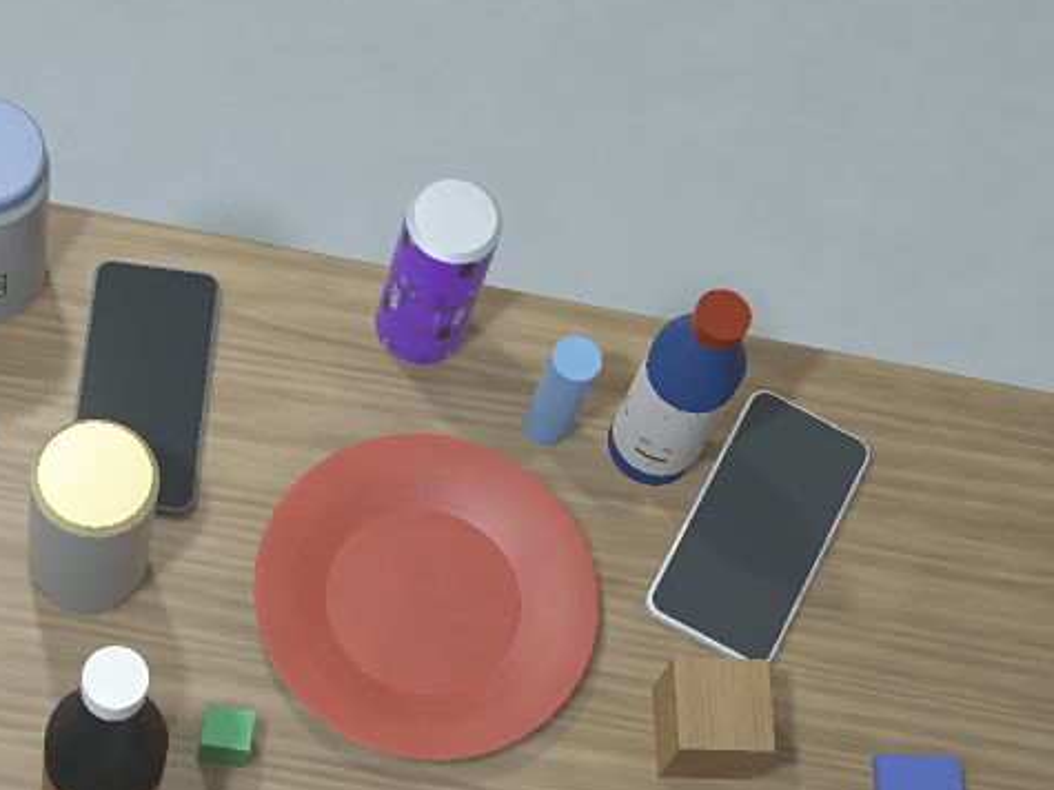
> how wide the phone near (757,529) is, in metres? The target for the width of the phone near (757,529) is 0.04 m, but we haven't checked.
0.08 m
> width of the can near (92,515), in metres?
0.06 m
